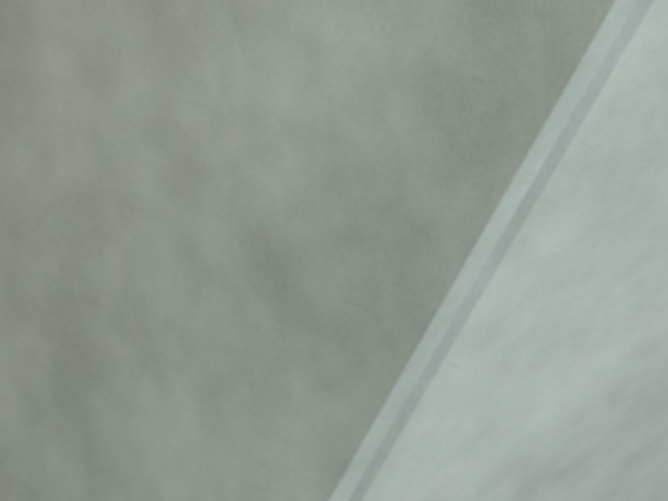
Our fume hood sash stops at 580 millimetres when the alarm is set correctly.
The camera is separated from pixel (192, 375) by 735 millimetres.
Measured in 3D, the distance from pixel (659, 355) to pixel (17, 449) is 182 millimetres.
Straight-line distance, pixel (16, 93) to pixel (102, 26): 45 millimetres.
